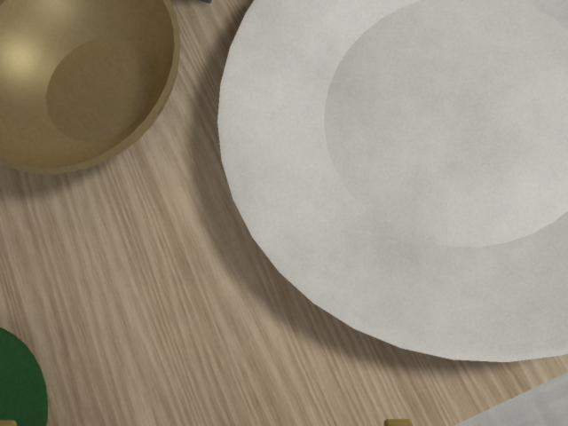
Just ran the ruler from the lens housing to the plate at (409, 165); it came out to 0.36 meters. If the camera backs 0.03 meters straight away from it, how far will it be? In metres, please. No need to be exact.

0.39

